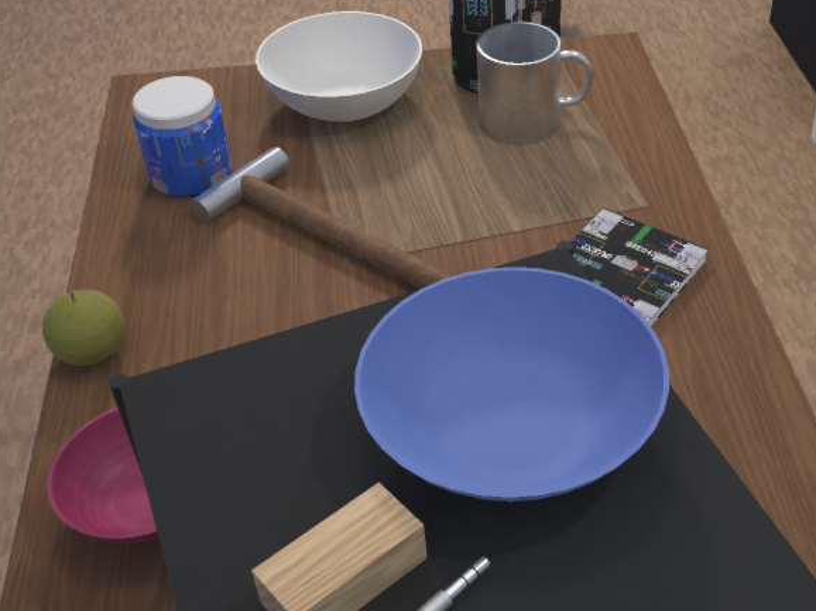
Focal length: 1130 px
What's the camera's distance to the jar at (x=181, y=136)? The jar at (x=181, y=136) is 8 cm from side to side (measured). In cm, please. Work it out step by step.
Physical span ≈ 8.0 cm, as given
Endpoints: (141, 146), (223, 126)
Span in pixels = √((223 - 141)² + (146 - 126)²) = 84 px
Distance from the camera = focal length · physical span / span in pixels = 1130 · 8.0 / 84 = 107.6 cm
